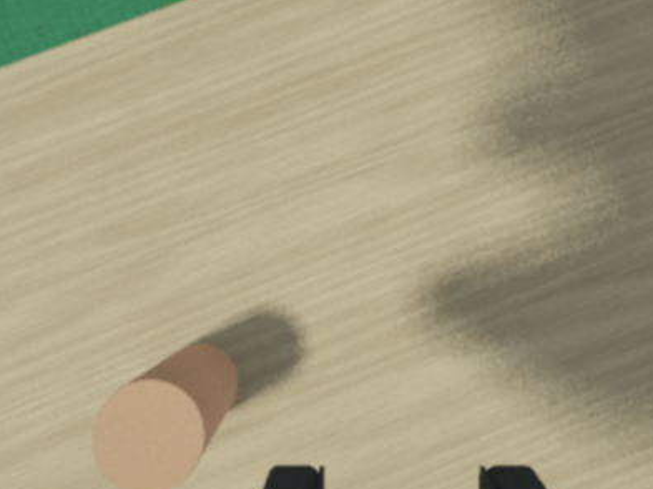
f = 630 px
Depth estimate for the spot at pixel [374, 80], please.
Around 27.5 cm

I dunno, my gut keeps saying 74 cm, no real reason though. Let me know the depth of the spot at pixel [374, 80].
Around 27.5 cm

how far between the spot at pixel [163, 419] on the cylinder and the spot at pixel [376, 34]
Around 18.4 cm

